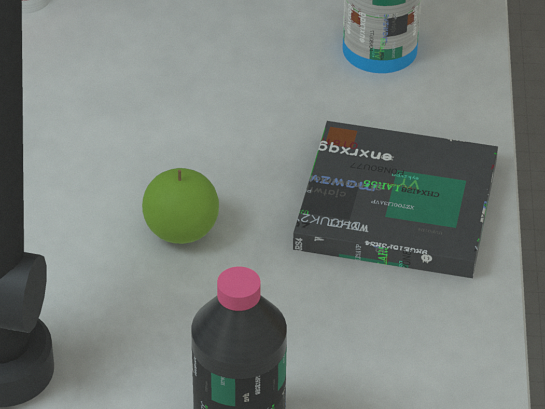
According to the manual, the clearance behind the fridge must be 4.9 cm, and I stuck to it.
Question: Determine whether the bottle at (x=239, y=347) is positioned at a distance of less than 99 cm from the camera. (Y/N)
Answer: N

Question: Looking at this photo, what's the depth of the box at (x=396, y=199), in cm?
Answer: 165

